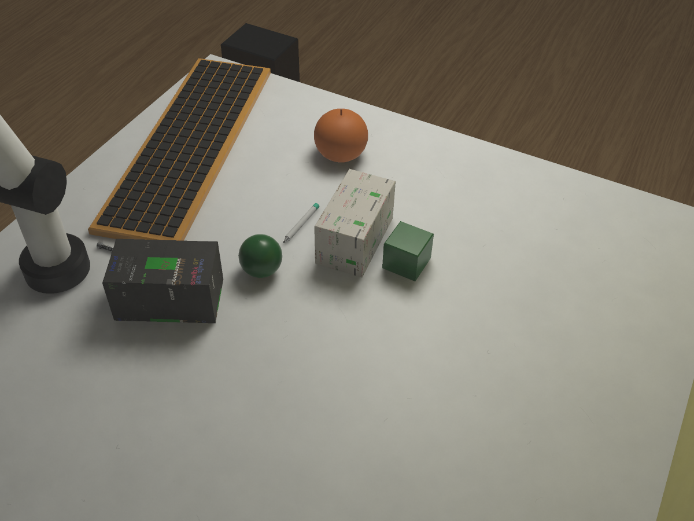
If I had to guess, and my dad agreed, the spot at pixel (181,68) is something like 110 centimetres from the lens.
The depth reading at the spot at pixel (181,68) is 292.7 centimetres.
